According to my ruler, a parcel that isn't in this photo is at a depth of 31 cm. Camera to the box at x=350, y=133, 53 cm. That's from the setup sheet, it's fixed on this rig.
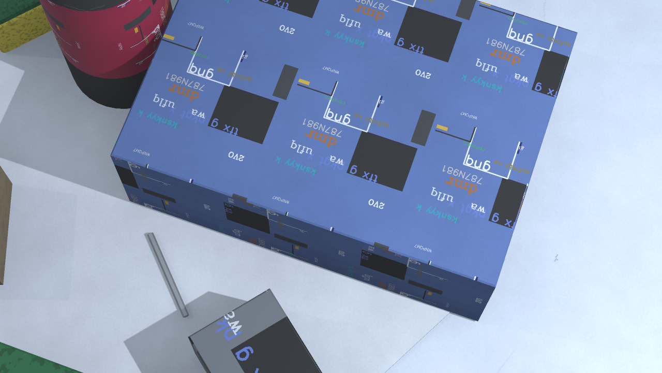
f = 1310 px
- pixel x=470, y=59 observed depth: 54.1 cm
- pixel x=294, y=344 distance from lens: 52.8 cm
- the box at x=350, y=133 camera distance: 53 cm
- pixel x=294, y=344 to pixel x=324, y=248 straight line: 4.3 cm
